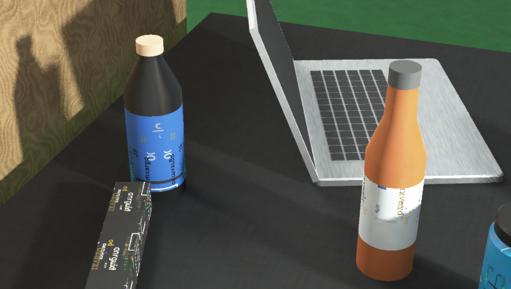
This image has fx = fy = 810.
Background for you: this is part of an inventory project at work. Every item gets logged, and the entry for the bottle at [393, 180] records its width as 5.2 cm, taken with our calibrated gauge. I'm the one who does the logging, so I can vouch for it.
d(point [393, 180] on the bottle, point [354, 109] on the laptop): 33 cm.
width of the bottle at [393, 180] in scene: 5.2 cm.
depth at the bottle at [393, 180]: 69.3 cm.
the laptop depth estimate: 101.4 cm.
